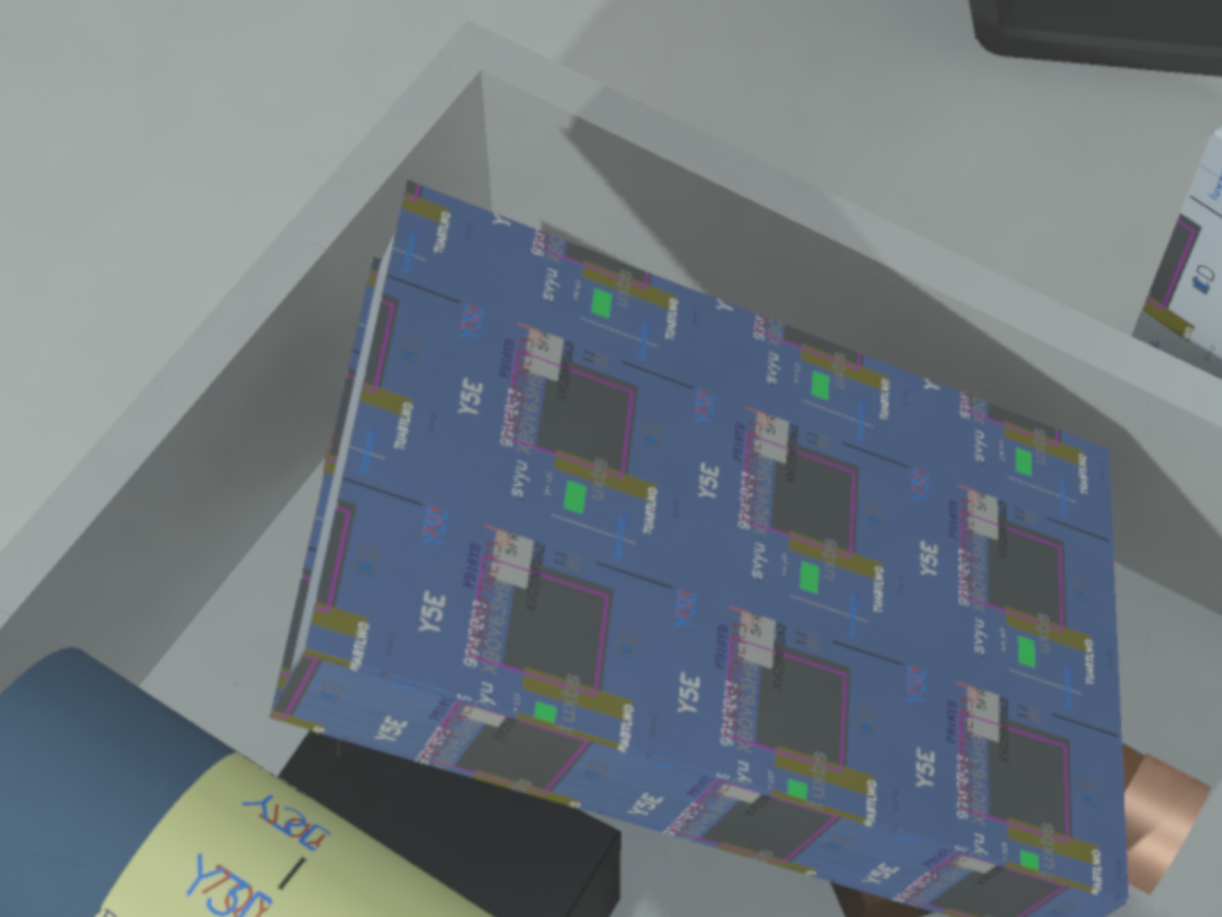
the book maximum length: 185 mm
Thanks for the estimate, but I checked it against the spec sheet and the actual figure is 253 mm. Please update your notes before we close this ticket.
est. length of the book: 253 mm
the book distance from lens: 558 mm
